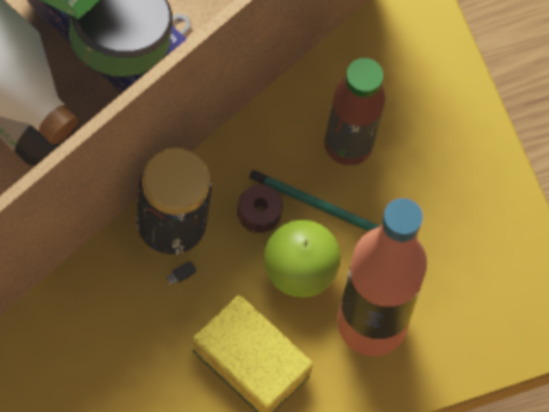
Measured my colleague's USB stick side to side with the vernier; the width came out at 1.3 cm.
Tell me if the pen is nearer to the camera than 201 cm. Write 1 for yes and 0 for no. 0
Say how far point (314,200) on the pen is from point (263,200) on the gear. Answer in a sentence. The distance from point (314,200) on the pen to point (263,200) on the gear is 4 cm.
